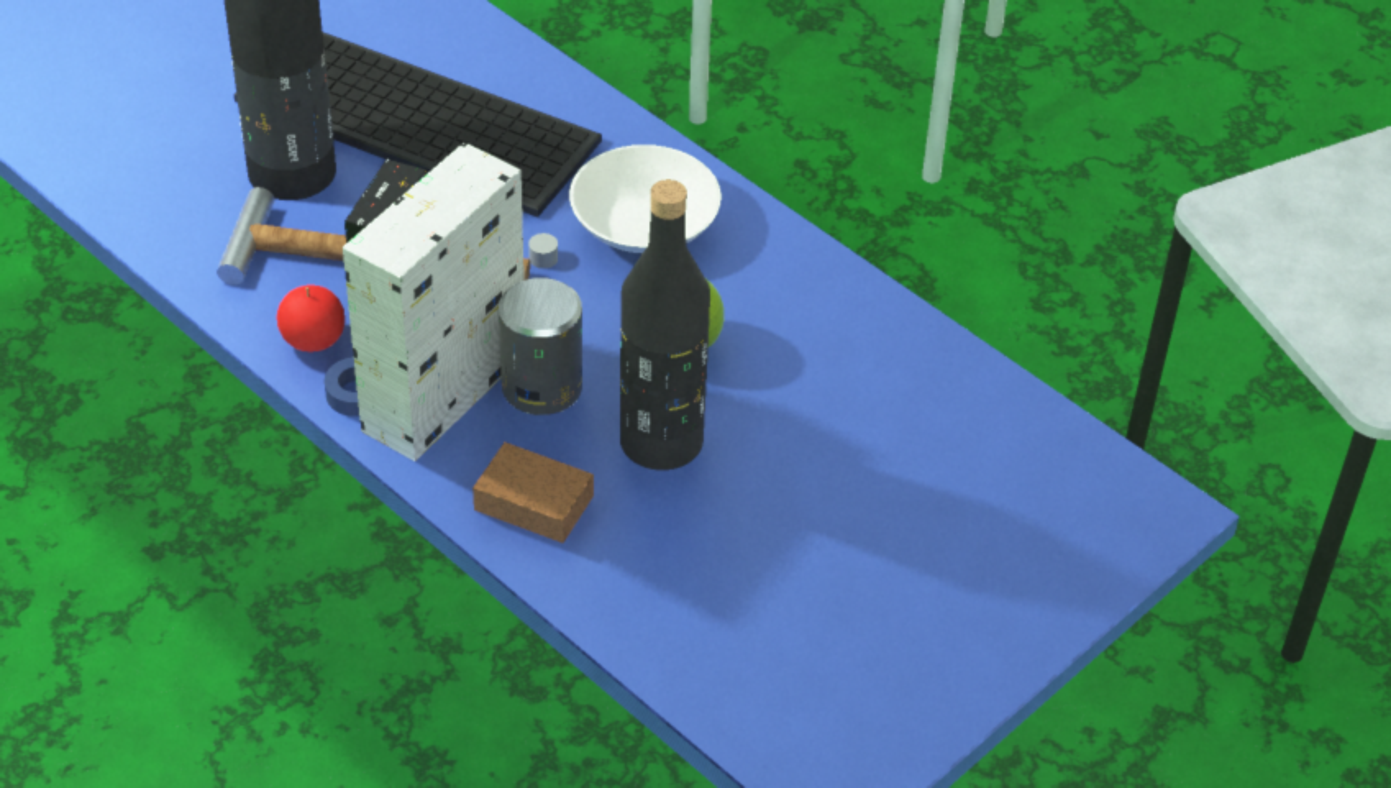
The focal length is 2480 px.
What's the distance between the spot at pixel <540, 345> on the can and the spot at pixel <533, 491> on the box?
0.13 meters

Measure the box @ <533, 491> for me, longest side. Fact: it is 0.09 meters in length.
0.09 meters

